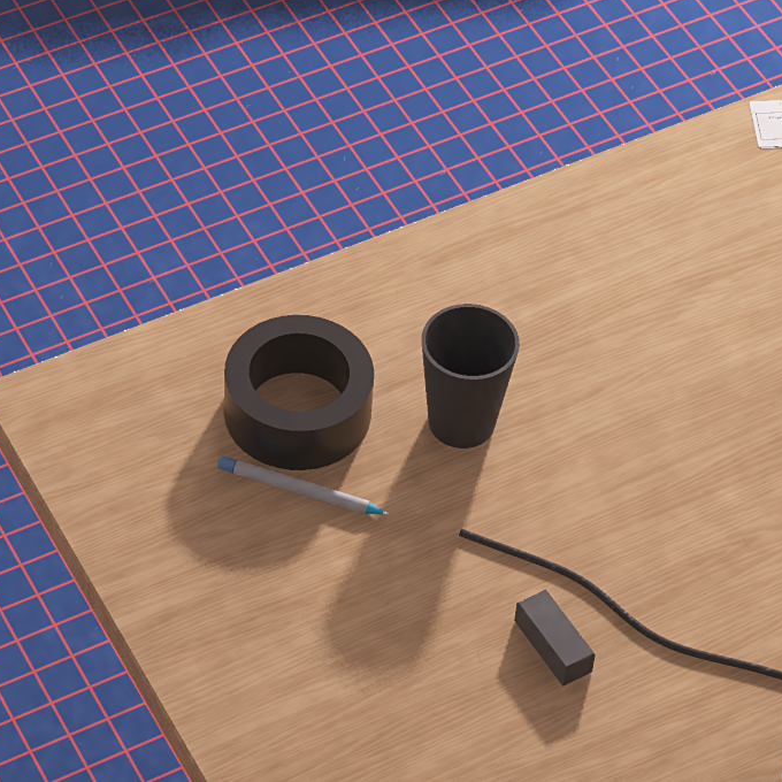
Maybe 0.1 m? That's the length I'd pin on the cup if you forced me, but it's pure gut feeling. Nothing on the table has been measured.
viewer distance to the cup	2.32 m
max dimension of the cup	0.11 m
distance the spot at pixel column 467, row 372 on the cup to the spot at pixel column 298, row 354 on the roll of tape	0.13 m
